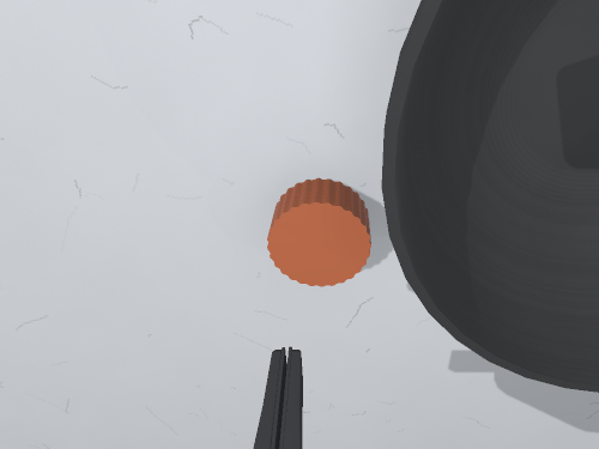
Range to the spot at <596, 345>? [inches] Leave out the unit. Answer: 5.7
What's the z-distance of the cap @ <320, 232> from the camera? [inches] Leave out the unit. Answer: 6.5
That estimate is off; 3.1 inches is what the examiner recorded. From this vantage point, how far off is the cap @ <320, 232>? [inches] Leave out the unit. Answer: 3.1
